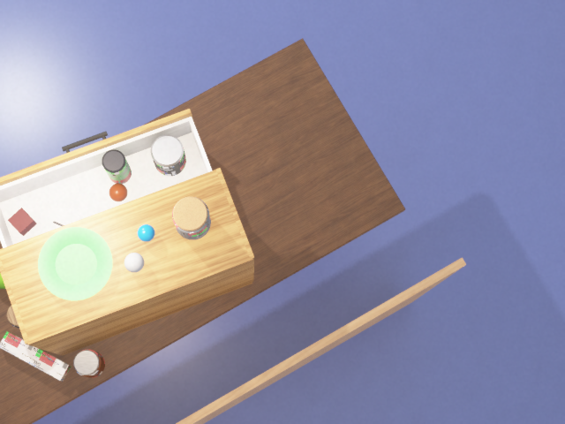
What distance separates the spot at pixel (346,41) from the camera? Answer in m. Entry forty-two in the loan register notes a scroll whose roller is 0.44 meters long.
About 3.77 meters from the camera.
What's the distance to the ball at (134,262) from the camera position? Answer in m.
Maybe 2.42 meters.
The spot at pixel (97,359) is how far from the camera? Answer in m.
About 2.77 meters.
